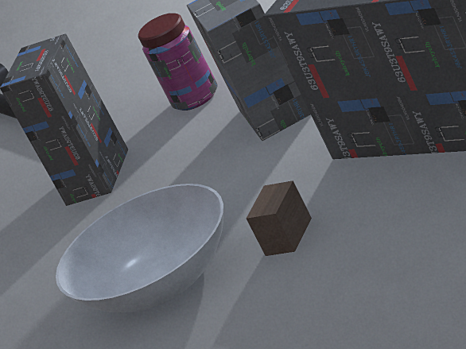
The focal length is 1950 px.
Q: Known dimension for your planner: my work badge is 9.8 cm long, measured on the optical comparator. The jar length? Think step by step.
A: Distance from the camera ≈ 232.5 cm
Edge pixels: (155, 18), (199, 105)
Span in the image = √((199 - 155)² + (105 - 18)²) = 97 px
Actual span = distance from the camera · span in the image / focal length = 232.5 · 97 / 1950 = 11.6 cm
